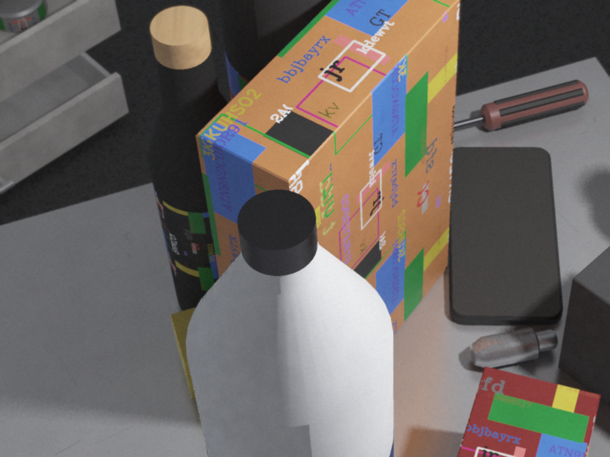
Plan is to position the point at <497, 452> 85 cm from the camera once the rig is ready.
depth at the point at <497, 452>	71.8 cm.
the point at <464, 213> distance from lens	90.8 cm.
